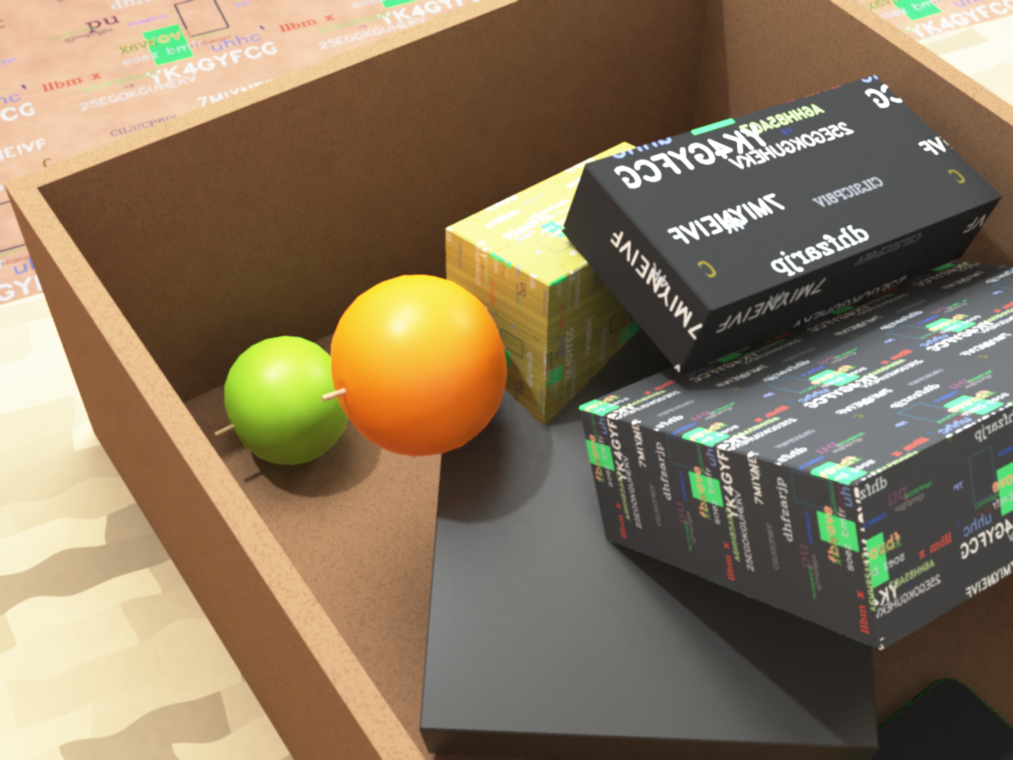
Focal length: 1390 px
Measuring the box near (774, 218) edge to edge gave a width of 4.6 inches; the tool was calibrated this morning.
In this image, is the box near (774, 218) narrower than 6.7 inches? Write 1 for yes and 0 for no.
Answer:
1
